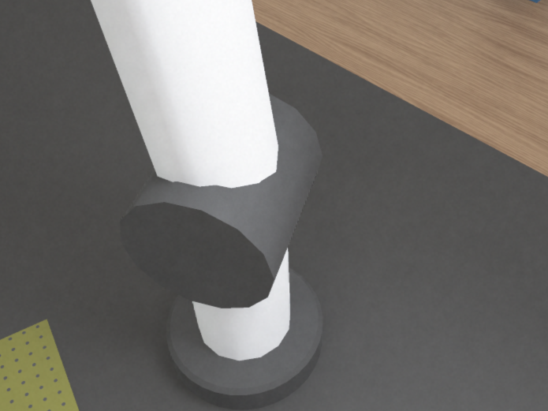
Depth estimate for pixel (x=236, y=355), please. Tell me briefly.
The distance from the camera to pixel (x=236, y=355) is 516 millimeters.

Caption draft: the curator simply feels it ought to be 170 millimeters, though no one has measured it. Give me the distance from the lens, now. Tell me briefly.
Pixel (x=236, y=355) sits 516 millimeters from the camera.

